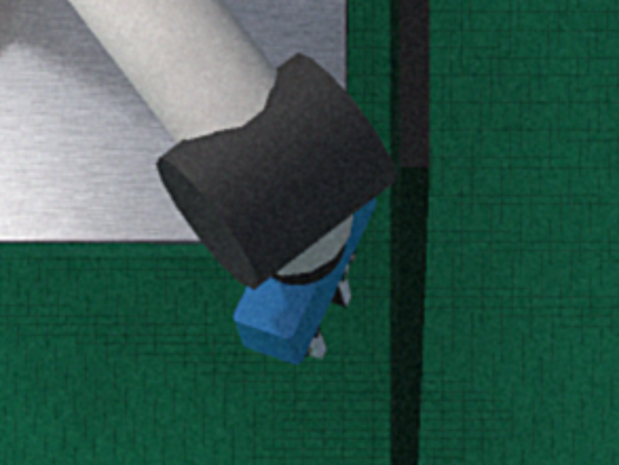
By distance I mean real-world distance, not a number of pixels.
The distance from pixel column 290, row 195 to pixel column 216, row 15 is 0.13 m.
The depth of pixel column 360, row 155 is 3.57 m.
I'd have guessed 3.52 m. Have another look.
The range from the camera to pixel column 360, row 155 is 3.57 m.
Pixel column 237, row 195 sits 3.55 m from the camera.
